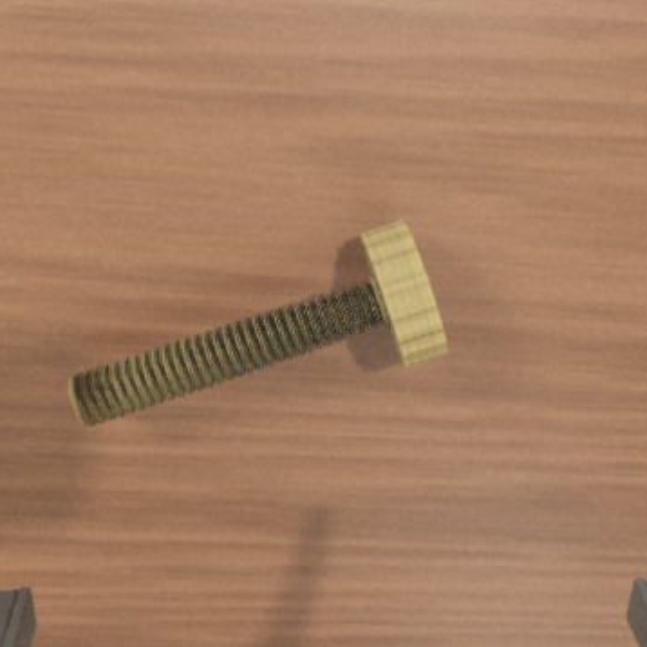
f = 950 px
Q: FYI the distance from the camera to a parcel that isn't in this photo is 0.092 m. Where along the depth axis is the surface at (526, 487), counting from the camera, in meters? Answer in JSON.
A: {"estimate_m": 0.307}
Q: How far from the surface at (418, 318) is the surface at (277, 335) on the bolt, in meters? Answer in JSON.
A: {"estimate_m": 0.038}
